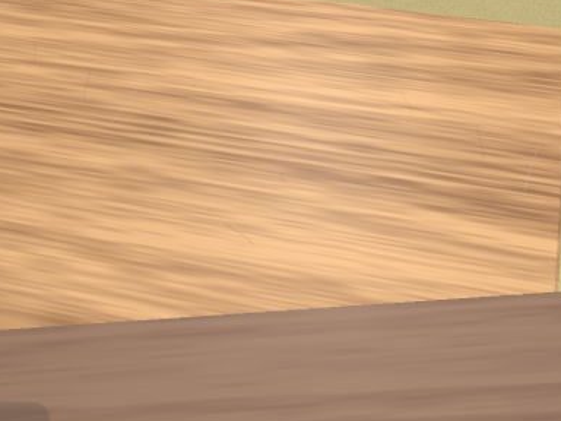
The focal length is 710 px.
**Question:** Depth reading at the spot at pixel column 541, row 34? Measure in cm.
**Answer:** 34.5cm

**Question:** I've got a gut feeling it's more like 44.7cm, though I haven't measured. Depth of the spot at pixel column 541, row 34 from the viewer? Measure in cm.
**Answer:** 34.5cm

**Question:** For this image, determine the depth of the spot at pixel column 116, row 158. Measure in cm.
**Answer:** 32.2cm

